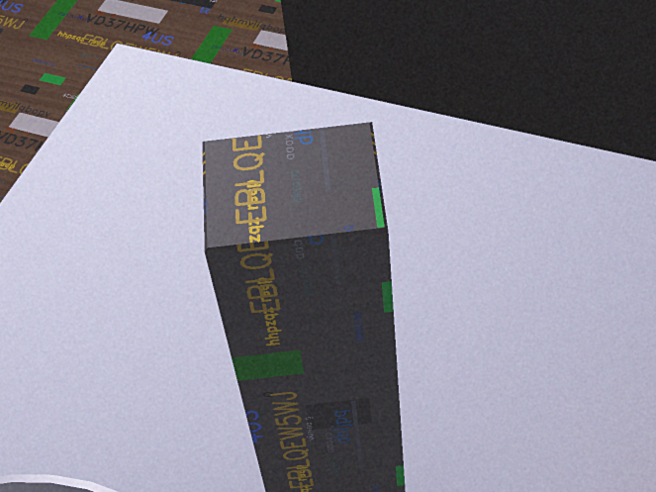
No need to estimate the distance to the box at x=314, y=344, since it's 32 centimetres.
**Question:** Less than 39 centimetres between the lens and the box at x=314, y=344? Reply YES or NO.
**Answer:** YES

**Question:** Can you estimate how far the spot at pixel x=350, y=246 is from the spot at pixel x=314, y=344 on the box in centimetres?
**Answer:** 4

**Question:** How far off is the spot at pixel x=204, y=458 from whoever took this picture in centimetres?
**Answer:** 48

